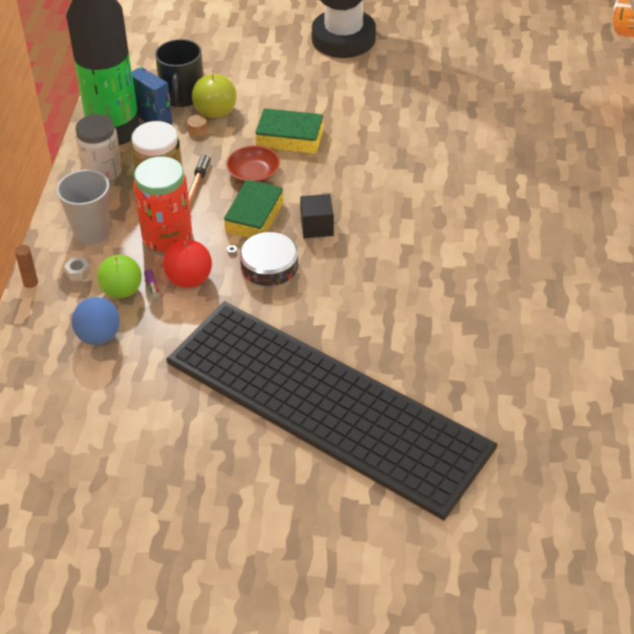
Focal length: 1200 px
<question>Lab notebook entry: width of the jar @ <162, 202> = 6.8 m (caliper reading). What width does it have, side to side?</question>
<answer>That 6.8 m doesn't fit this picture. I'd estimate 0.08 m.</answer>
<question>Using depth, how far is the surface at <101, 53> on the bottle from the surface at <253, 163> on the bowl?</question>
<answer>approximately 0.3 m</answer>
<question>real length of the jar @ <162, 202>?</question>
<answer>approximately 0.13 m</answer>
